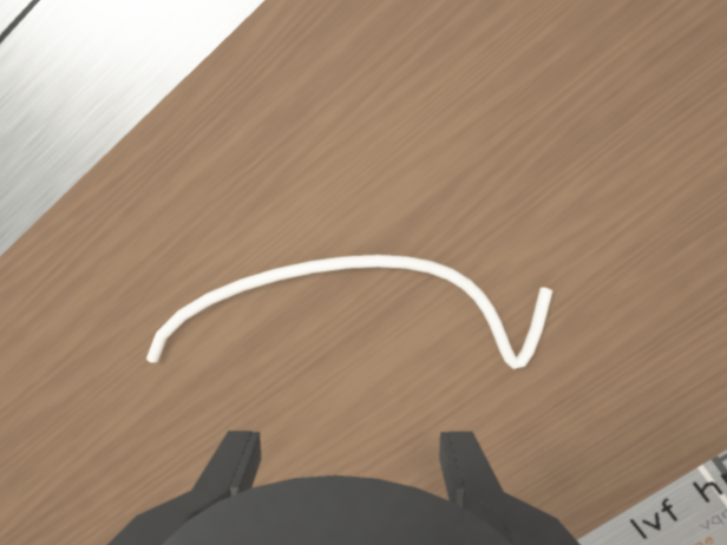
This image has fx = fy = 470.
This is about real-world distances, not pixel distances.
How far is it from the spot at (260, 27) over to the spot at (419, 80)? 7.5 centimeters.
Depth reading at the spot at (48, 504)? 27.2 centimeters.
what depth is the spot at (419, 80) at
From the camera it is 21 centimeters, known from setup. 21 centimeters.
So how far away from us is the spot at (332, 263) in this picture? 22.6 centimeters.
